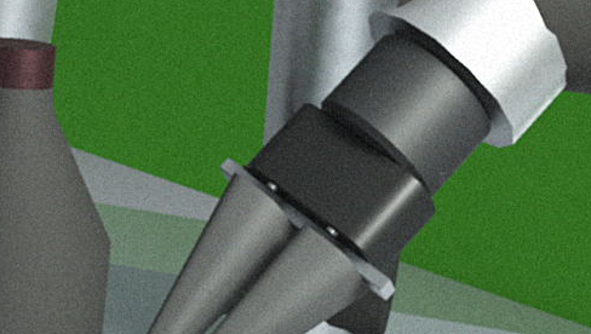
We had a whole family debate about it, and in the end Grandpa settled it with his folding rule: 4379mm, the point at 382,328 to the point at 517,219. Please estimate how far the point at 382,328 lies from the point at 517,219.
Straight line: 4379mm.
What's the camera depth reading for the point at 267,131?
1330mm.
